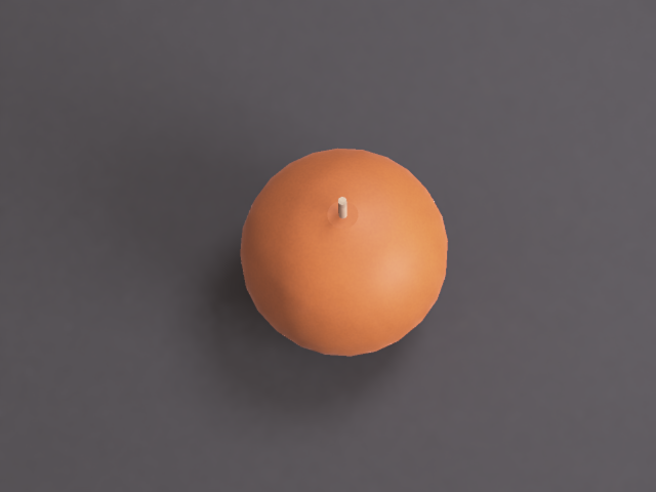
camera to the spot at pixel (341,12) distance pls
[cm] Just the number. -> 78.6
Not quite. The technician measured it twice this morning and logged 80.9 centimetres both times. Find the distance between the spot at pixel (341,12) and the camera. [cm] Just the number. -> 80.9
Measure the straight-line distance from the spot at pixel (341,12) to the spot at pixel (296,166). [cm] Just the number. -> 9.5
